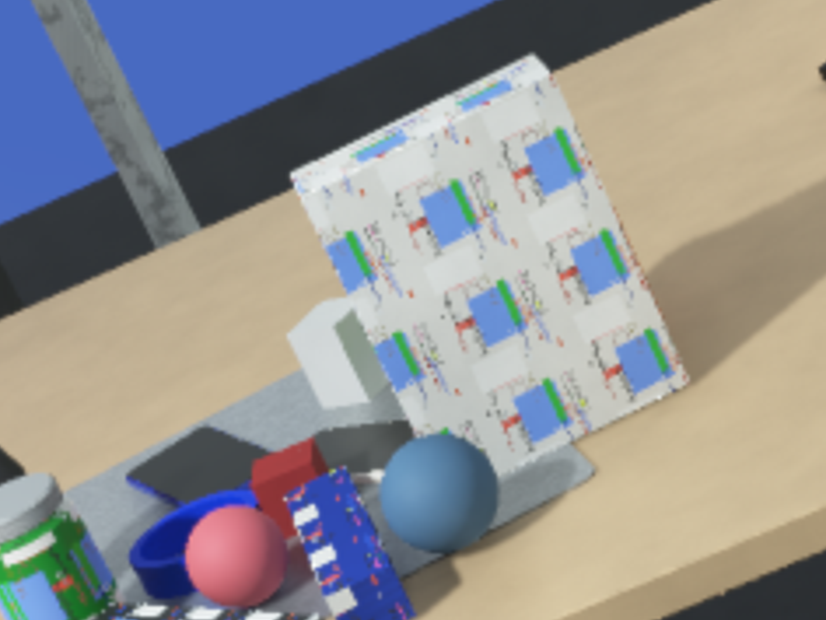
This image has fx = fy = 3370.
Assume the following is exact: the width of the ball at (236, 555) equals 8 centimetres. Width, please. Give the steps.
Real span = 8.0 cm, as given
No estimate is needed, so the answer is 8.0 cm.
